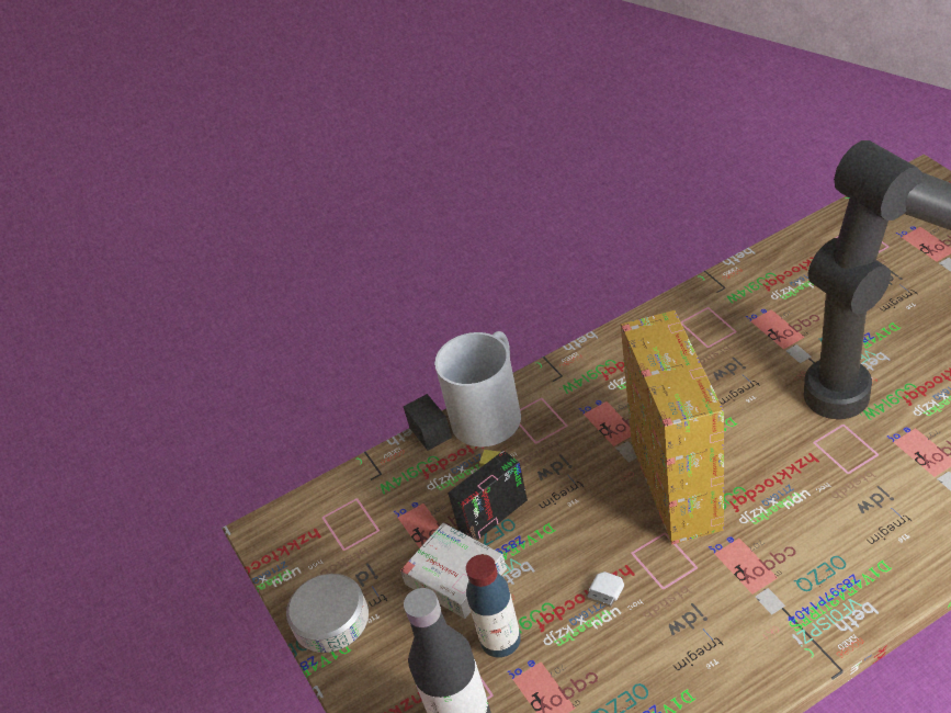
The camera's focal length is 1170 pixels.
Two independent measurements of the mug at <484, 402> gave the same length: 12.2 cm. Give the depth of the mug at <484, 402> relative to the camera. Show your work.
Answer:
Physical size ≈ 12.2 cm (your figure)
Edges: (468, 334), (487, 445)
Apparent size = √((487 − 468)² + (445 − 334)²) = 113 px
Distance = focal length × physical size / apparent size = 1170 × 12.2 / 113 = 126.3 cm
